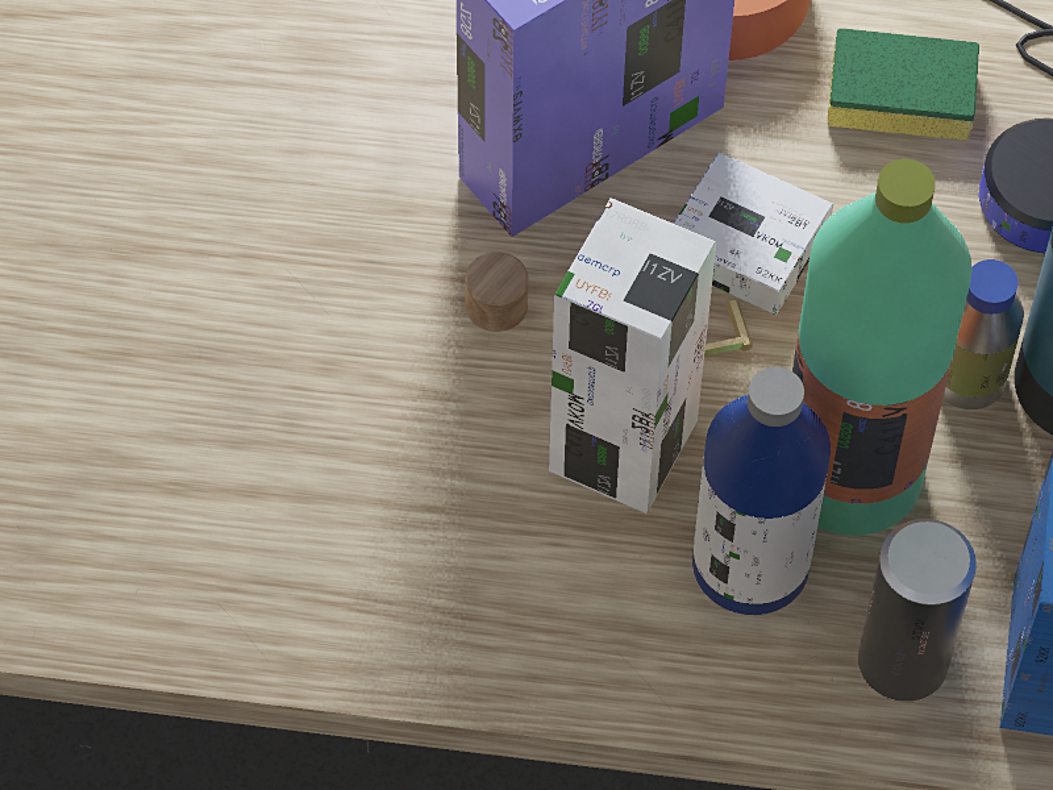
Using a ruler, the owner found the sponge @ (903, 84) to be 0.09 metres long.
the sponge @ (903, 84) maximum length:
0.09 metres
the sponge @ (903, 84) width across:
0.06 metres
